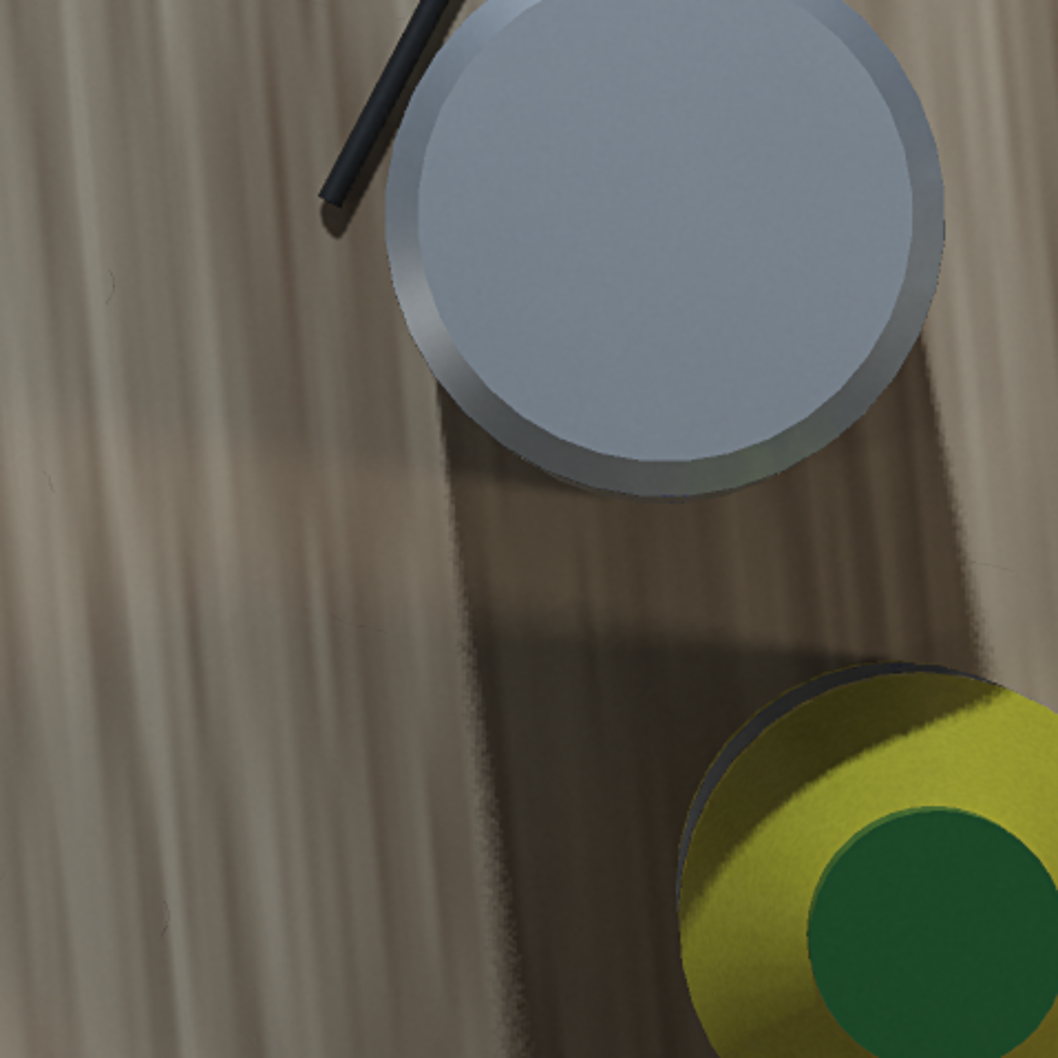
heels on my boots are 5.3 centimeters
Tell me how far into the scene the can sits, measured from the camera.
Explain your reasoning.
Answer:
Physical size ≈ 6.6 cm
Edges: (467, 414), (862, 18)
Size in the image = sqrt((862 - 467)^2 + (414 - 18)^2) = 559 px
Focal length ≈ 5970 px
Depth = focal length * physical size / size in the image = 5970 * 6.6 / 559 = 70.5 cm
